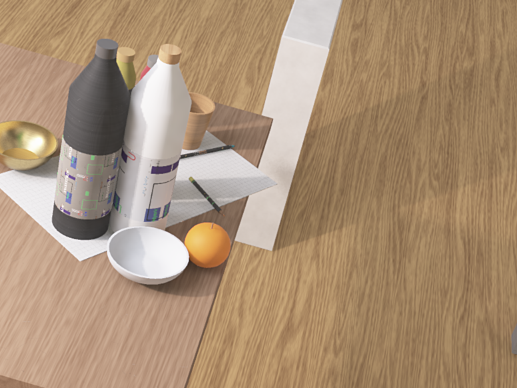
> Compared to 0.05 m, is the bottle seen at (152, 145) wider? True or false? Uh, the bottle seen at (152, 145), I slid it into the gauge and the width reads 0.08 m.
true
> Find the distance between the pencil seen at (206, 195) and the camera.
about 1.76 m
